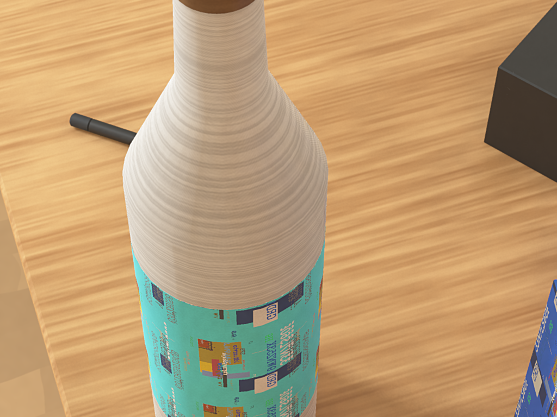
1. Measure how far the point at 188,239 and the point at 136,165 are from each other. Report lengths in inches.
1.3 inches
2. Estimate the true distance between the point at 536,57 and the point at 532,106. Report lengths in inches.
1 inch
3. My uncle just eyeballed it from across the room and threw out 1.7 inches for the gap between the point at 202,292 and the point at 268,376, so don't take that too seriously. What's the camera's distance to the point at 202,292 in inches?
20.6 inches
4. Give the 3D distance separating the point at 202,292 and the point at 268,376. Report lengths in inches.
2.8 inches
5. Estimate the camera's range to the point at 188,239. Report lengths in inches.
19.7 inches
